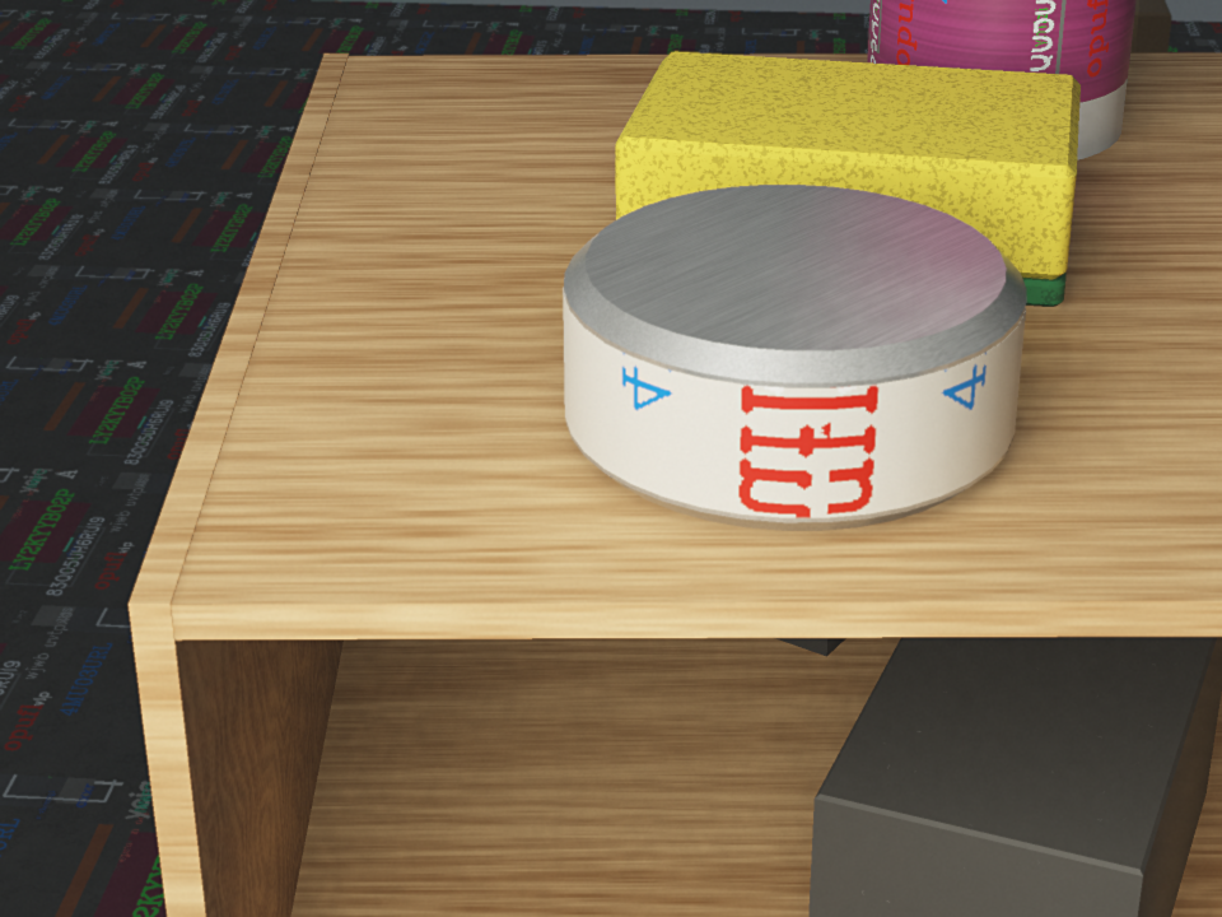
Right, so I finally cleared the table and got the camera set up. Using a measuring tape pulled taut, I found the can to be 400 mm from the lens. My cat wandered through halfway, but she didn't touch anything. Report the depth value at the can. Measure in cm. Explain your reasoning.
Depth = 40.0 cm (given)
No estimate is needed, so the answer is 40.0 cm.
